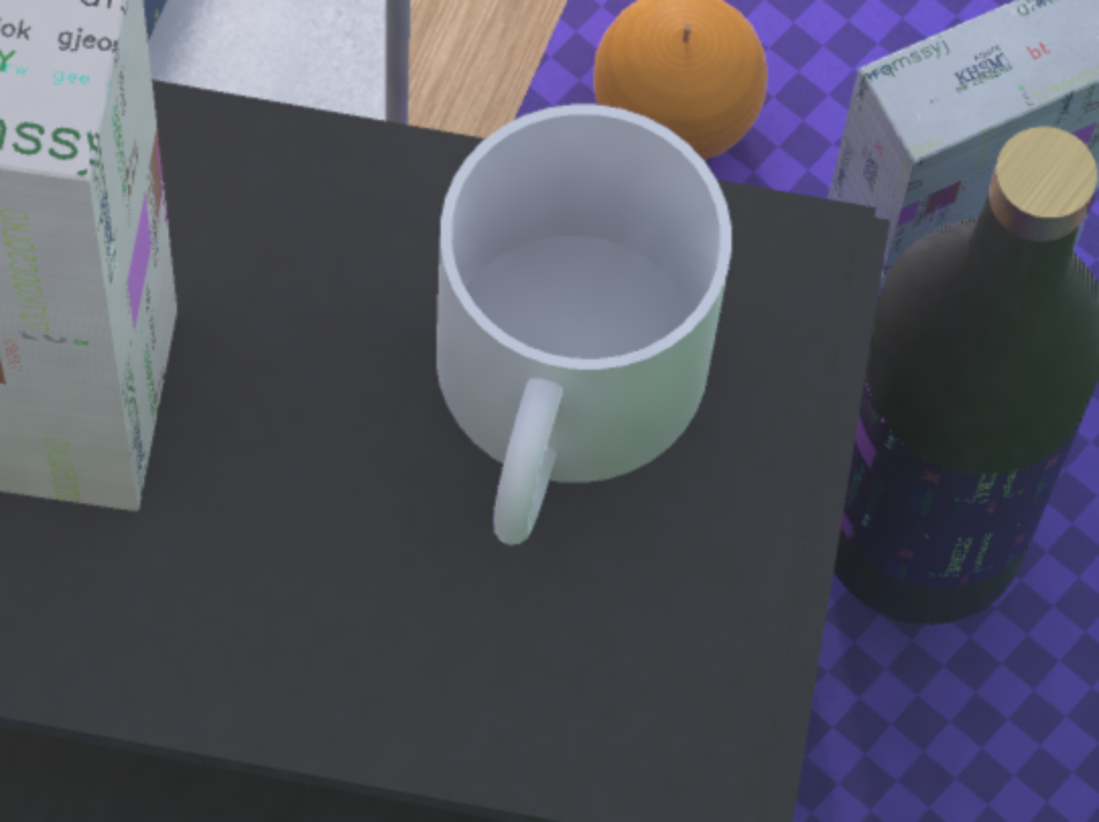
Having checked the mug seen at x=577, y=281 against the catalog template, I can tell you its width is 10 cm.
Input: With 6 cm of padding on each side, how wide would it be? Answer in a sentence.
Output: Going by the figure you gave, it's 22 cm.
